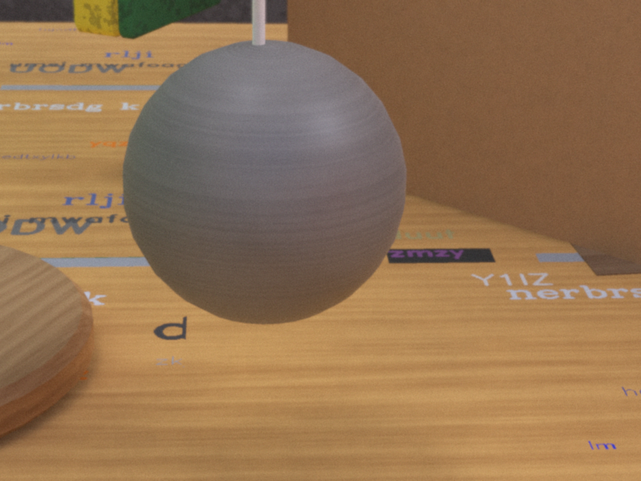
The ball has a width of 6.4 centimetres.
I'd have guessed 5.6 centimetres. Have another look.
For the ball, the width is 6.4 centimetres.
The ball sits 31.8 centimetres from the camera.
